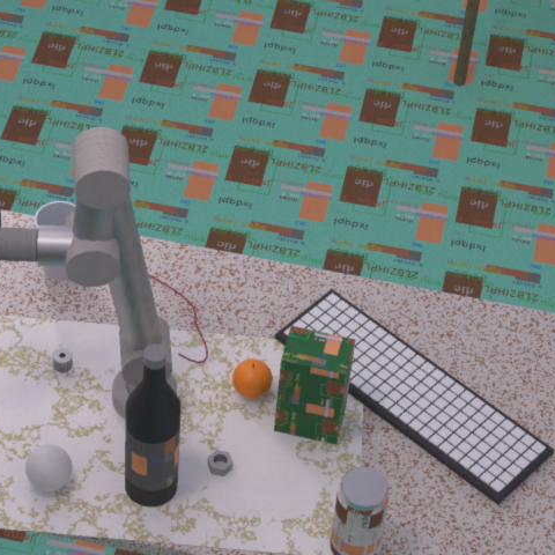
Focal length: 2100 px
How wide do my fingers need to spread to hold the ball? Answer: In reality, the ball is 0.06 m wide.
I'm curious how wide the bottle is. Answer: The span of the bottle from edge to edge is 0.07 m.
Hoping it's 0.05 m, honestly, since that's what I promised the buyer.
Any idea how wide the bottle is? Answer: Width-wise, the bottle comes in at 0.07 m.
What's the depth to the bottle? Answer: Seen from the camera, the bottle lies at a depth of 2.85 m.
